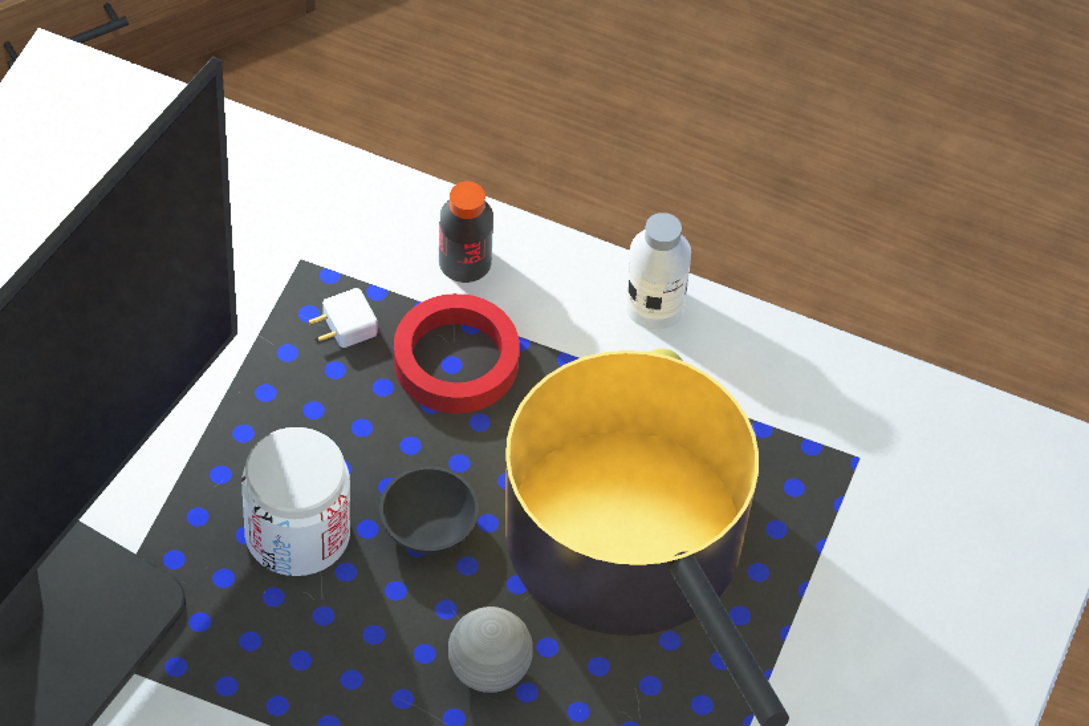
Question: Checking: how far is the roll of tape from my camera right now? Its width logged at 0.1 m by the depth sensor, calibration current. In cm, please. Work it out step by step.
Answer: True span = 10.0 cm (given)
Endpoints: (394, 353), (517, 353)
Span in pixels = 517 − 394 = 123 px
Focal length ≈ 3360 px
Distance from the camera = focal length × true span / span in pixels = 3360 × 10.0 / 123 = 273.2 cm
